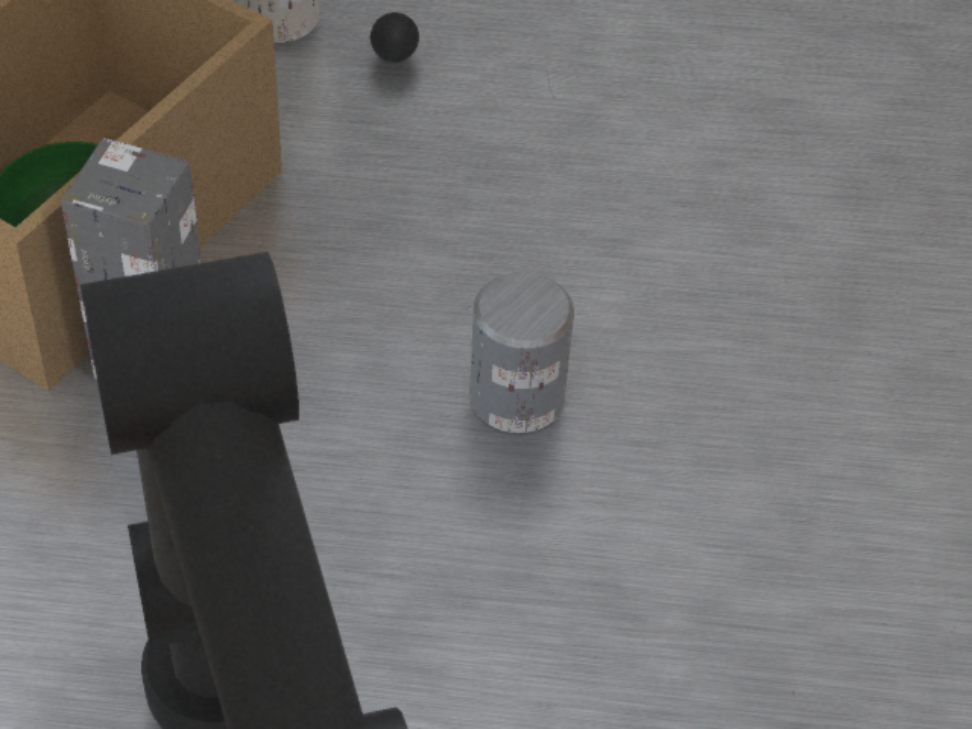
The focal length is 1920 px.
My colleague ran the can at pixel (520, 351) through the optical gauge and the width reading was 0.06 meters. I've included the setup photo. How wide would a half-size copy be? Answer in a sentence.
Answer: It works out to 0.03 meters.
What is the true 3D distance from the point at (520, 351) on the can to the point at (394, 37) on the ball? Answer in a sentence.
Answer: It comes to 0.36 meters.
